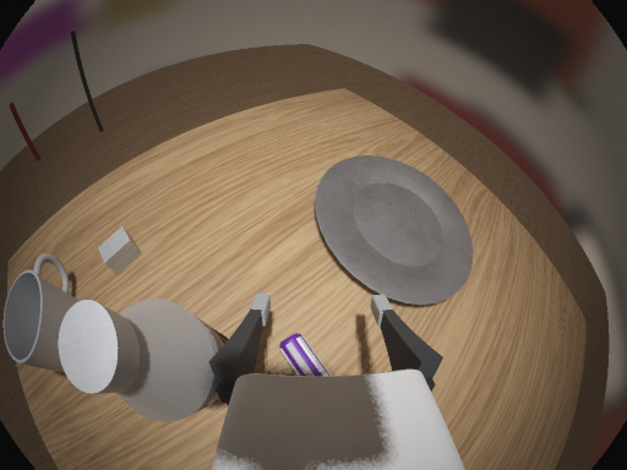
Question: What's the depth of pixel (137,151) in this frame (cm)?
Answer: 135.4

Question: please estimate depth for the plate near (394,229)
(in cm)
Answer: 29.3

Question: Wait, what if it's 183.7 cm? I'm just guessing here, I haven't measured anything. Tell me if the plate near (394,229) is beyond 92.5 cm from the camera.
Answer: No.

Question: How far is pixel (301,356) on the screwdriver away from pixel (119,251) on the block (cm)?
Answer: 21.9

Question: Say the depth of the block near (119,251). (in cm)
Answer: 18.3

